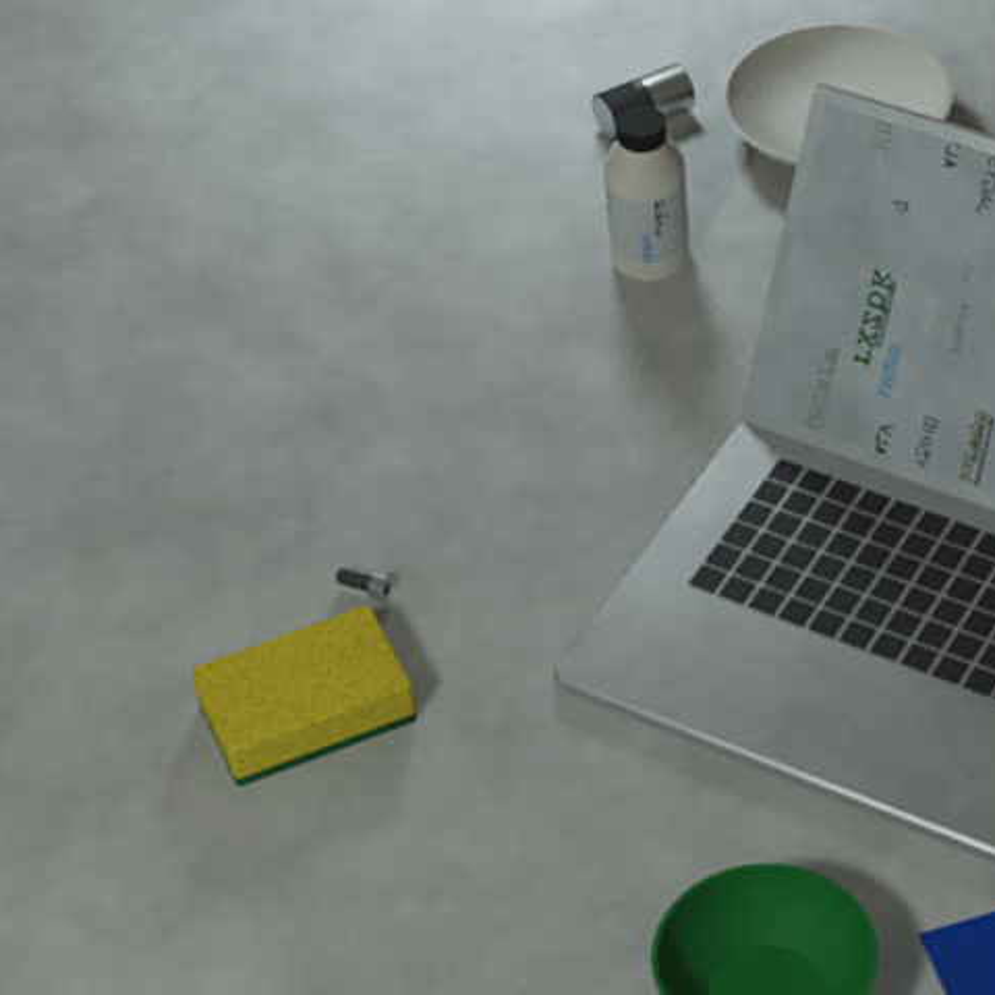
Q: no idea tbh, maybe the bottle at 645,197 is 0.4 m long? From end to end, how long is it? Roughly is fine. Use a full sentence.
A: The true length of the bottle at 645,197, not its pixel size, is 0.1 m.
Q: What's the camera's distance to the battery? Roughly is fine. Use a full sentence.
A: The battery sits 2 m from the camera.
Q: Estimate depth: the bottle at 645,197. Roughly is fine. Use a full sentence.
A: The distance from the camera to the bottle at 645,197 is 1.9 m.
